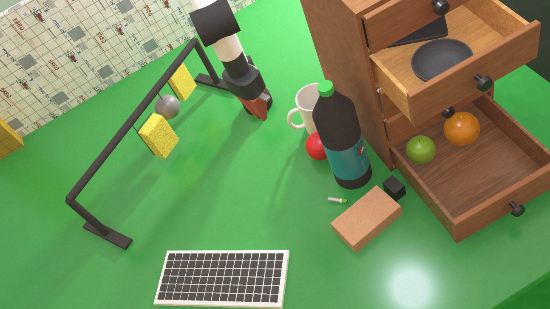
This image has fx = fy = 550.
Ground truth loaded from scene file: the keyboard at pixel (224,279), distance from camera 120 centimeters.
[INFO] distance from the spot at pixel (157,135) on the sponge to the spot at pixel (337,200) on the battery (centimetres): 48.1
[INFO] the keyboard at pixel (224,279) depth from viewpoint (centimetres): 120
